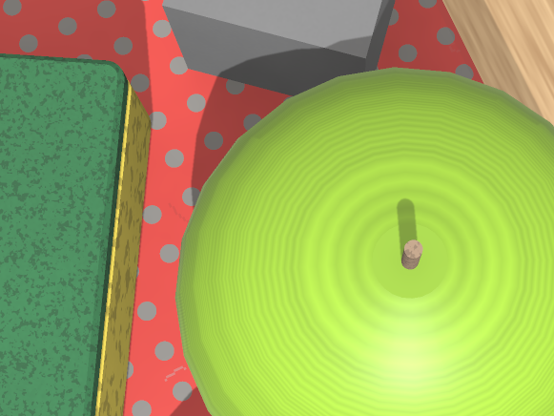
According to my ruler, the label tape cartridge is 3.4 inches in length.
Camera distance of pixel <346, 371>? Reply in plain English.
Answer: Its depth is about 7.2 inches.
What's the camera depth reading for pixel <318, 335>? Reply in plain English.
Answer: It's roughly 7.2 inches from the lens.
